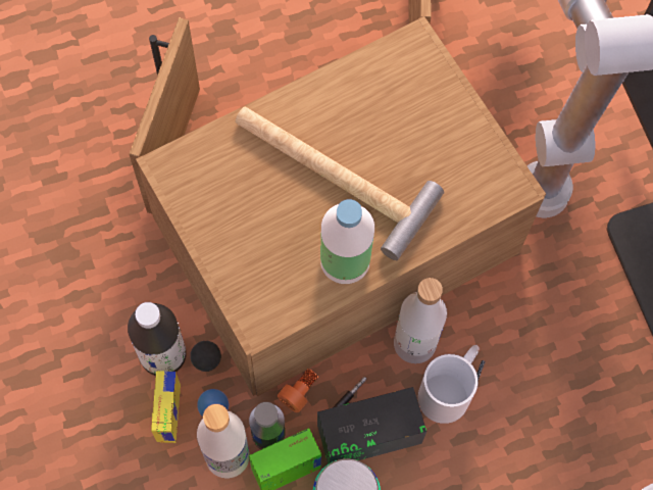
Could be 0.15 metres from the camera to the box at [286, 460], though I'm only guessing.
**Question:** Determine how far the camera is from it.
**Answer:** 1.59 metres

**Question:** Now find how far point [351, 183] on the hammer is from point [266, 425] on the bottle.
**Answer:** 0.32 metres

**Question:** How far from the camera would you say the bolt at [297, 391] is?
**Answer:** 1.68 metres

